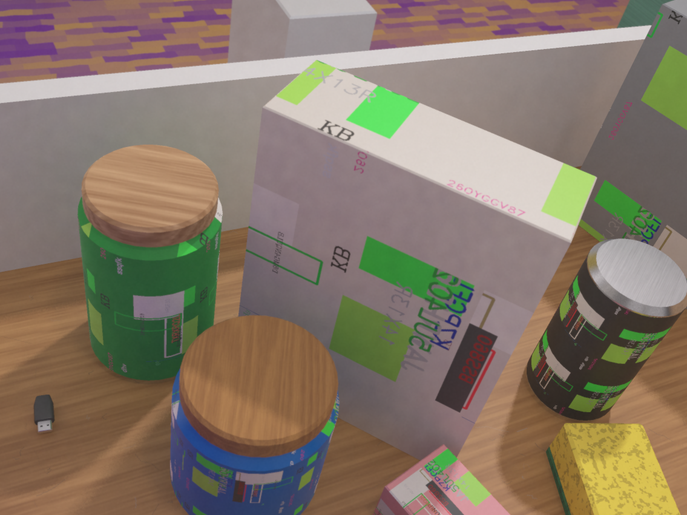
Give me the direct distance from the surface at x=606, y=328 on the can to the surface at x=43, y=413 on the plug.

Around 348 mm.

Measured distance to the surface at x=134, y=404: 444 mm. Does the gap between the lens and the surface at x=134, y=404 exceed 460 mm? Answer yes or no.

no

